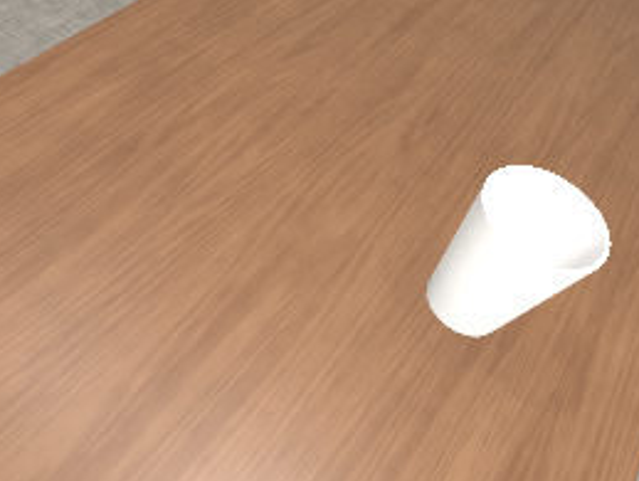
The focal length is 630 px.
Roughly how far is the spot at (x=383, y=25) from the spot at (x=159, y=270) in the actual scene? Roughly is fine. 38 centimeters
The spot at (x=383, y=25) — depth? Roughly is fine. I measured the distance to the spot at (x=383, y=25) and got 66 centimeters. 66 centimeters
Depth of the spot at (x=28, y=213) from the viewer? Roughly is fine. 40 centimeters
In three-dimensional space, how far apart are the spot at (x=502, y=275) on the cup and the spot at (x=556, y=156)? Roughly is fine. 26 centimeters
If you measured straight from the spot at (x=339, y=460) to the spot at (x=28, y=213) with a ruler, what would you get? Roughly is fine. 25 centimeters
